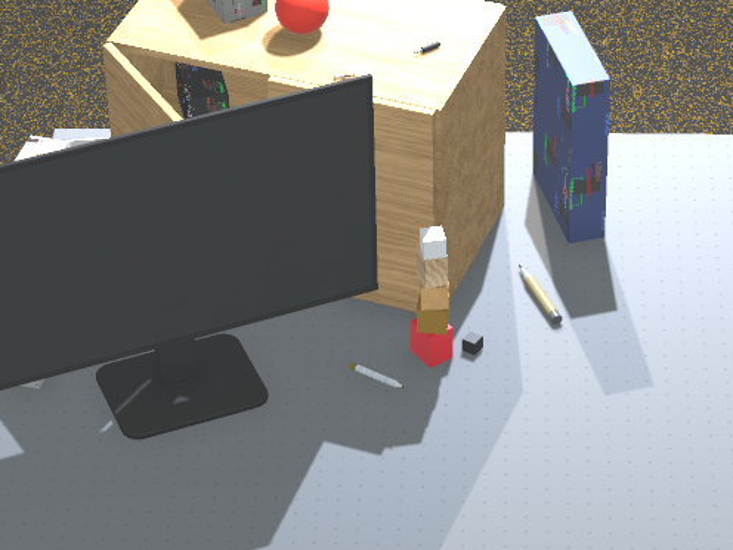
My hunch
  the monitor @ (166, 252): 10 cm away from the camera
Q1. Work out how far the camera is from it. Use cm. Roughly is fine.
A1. Depth: 410 cm.

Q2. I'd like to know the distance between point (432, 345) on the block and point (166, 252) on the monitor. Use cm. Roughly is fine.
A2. It's about 43 cm.

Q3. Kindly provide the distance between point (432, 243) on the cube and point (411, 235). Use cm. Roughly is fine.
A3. They're about 14 cm apart.

